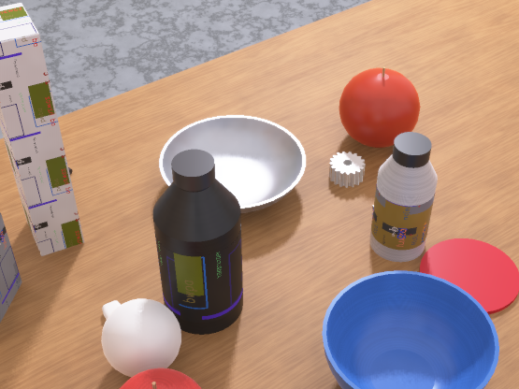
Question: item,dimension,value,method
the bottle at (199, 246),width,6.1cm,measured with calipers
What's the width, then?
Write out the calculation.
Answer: True span = 6.1 cm, as given
So the width is 6.1 cm.
